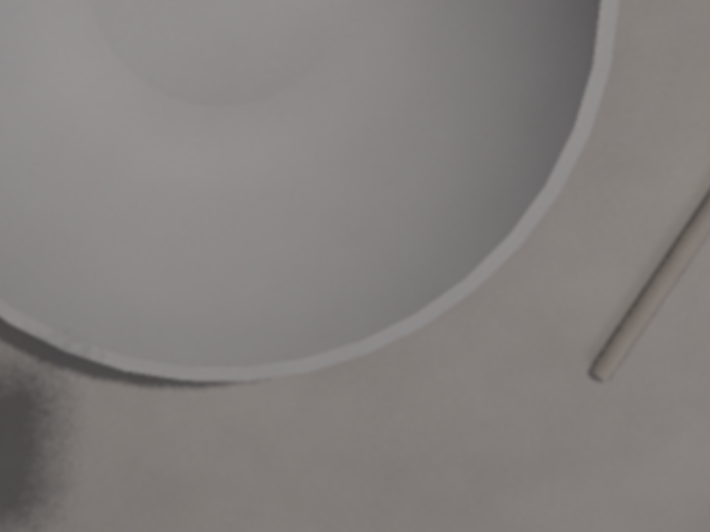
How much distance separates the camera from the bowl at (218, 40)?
10.5 inches

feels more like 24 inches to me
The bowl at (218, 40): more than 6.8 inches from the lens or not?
Yes

